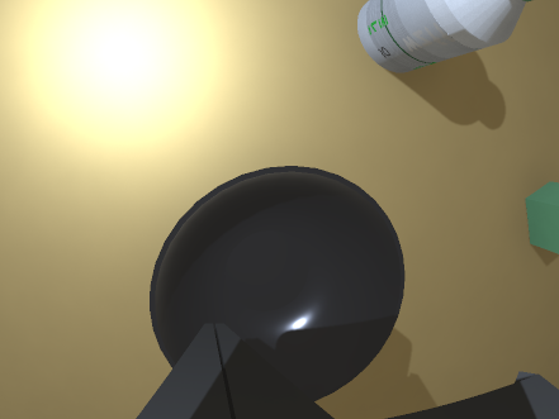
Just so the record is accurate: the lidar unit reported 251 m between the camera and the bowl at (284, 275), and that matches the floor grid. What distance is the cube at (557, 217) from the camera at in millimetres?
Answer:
Looks like 265 millimetres.
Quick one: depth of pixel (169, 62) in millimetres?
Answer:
About 217 millimetres.
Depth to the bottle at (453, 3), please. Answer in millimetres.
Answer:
Roughly 149 millimetres.
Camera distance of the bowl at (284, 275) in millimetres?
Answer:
I think there's been a mix-up: it looks like 251 millimetres, not 251 m.
